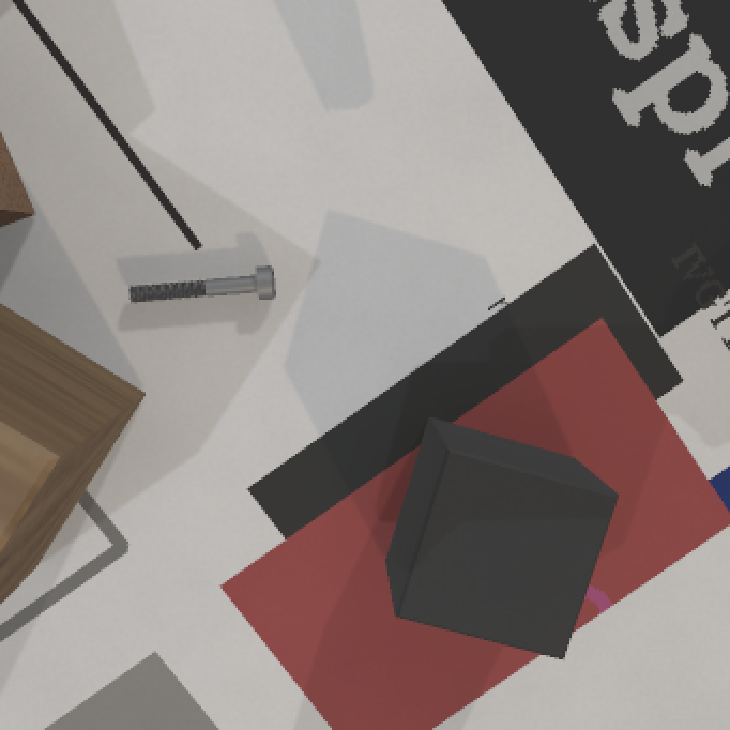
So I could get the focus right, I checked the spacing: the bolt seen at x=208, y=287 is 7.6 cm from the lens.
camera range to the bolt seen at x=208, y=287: 7.6 cm
